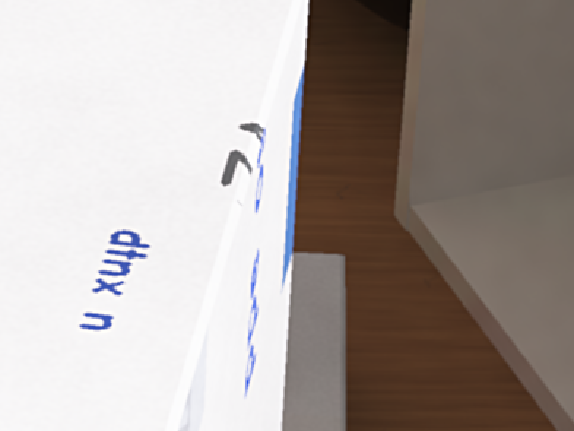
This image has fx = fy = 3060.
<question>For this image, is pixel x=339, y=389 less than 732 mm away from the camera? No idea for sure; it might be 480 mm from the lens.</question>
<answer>Yes.</answer>
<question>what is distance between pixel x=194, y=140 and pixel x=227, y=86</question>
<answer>Roughly 11 mm.</answer>
